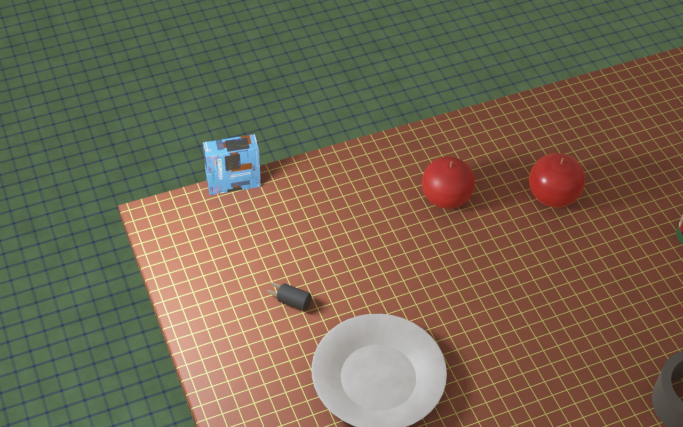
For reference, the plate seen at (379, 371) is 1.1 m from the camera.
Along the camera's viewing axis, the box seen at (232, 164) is 1.21 m out.
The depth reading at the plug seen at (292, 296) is 1.13 m.
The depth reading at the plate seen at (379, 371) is 1.1 m.
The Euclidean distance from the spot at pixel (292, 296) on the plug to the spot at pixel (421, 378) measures 0.15 m.
